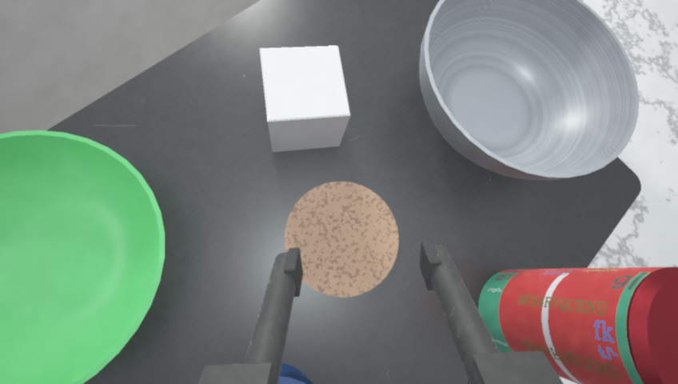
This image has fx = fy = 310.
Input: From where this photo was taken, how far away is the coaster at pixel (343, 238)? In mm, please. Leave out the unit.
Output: 241
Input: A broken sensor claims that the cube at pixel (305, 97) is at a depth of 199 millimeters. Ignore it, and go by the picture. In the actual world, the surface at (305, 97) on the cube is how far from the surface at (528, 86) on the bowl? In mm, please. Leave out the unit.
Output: 224
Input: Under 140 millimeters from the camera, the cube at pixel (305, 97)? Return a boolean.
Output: False
